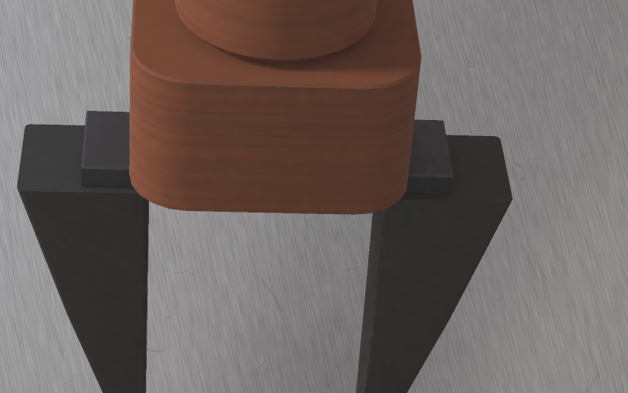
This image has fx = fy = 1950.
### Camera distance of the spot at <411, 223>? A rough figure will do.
About 0.47 m.

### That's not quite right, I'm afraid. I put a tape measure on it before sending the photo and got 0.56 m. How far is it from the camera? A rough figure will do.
0.56 m.

